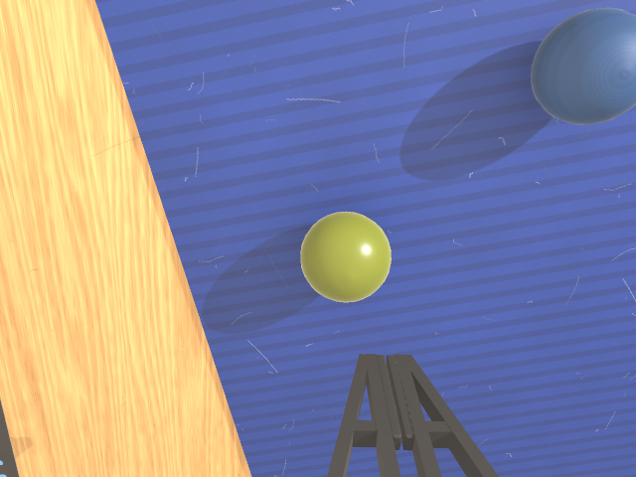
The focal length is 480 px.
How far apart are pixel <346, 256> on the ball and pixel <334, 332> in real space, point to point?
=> around 8 centimetres
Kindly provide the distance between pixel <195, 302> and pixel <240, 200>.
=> around 6 centimetres
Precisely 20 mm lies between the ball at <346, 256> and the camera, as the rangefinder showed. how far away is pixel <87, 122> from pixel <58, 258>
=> around 7 centimetres
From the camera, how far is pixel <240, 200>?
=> around 23 centimetres
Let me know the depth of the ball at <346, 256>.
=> I think there's been a mix-up: it looks like 20 centimetres, not 20 mm.
